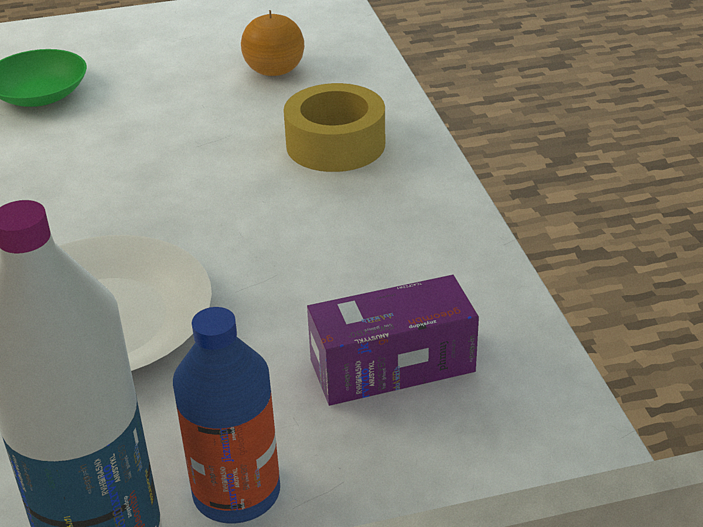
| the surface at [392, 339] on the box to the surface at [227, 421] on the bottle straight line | 18.9 cm |
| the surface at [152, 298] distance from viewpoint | 105 cm |
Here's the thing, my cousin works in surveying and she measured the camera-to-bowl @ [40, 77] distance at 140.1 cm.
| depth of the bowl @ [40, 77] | 140.1 cm |
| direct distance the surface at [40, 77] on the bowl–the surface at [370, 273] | 57.6 cm |
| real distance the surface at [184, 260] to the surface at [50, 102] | 38.6 cm |
